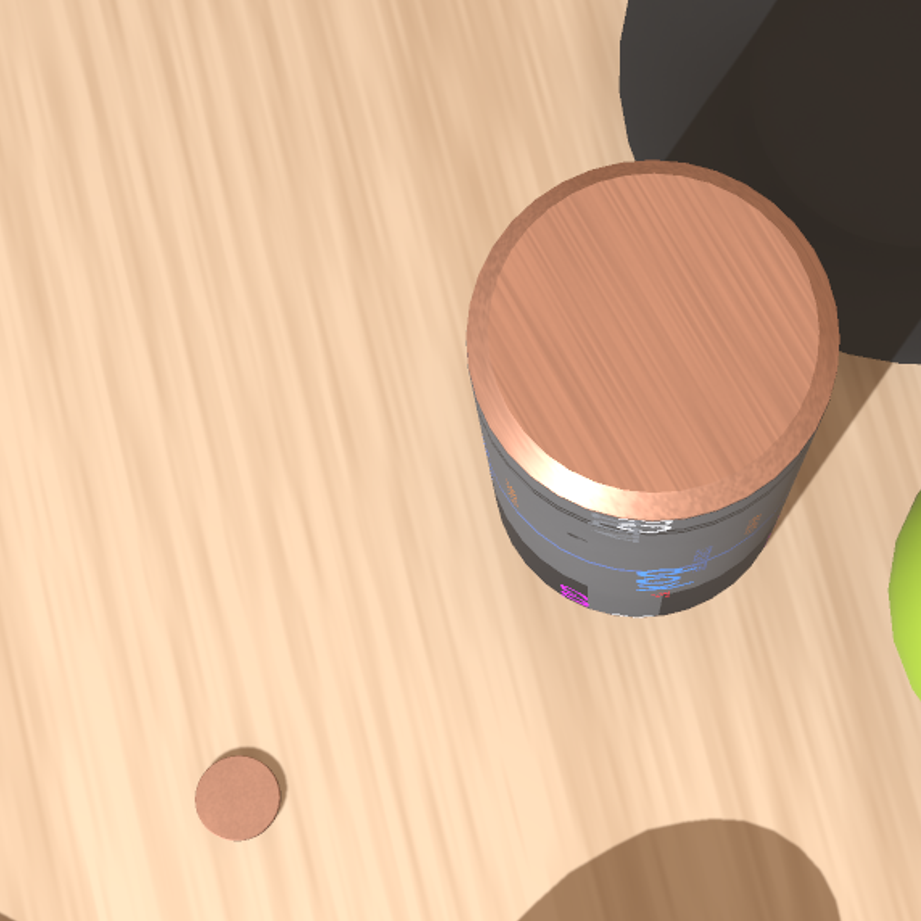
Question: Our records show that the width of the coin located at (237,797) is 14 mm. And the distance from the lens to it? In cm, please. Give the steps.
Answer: Real size = 1.4 cm (as stated)
Opposite edges: (195, 797), (280, 797)
Size in pixels = 280 - 195 = 85 px
Focal length: about 2160 px
Depth = focal length * real size / size in pixels = 2160 * 1.4 / 85 = 35.6 cm
